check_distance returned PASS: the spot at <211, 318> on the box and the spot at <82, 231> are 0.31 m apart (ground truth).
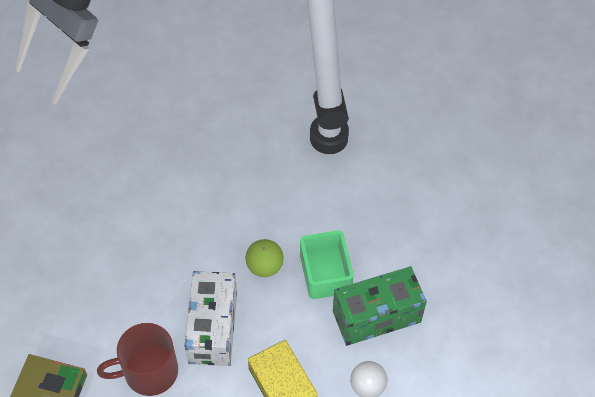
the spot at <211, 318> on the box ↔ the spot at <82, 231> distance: 0.31 m.
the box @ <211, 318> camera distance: 1.59 m.
